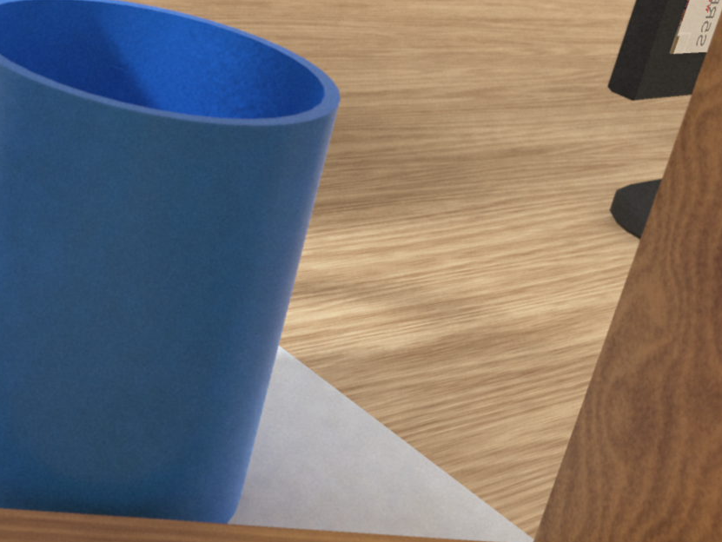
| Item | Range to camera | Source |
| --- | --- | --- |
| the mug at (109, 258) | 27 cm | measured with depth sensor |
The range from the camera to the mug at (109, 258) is 27 cm.
